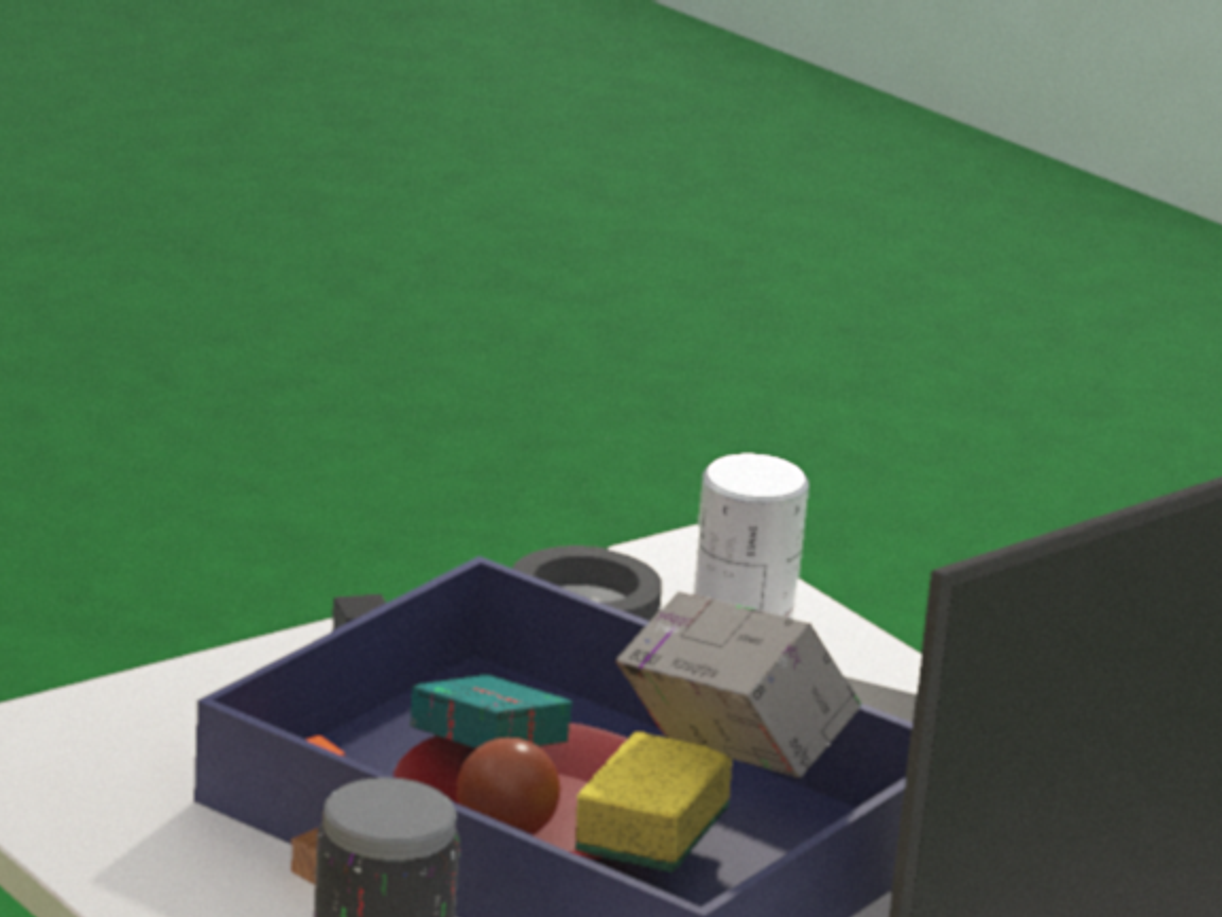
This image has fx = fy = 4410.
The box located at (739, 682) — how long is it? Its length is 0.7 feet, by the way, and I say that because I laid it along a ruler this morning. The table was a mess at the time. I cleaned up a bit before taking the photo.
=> No need to estimate: it's 0.7 feet.
